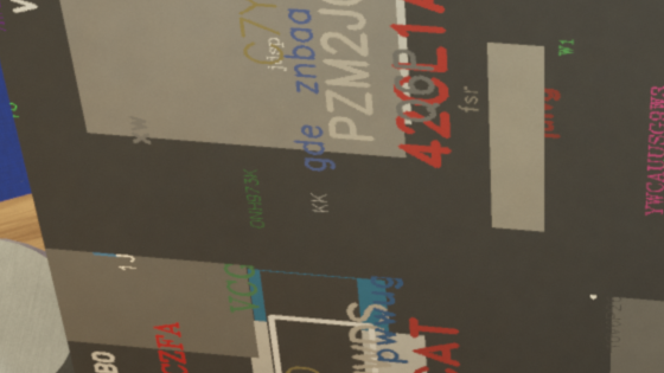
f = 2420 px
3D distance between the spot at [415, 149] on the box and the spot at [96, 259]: 4.3 inches
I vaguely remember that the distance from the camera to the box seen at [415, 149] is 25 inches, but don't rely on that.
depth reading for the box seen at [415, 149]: 24.7 inches
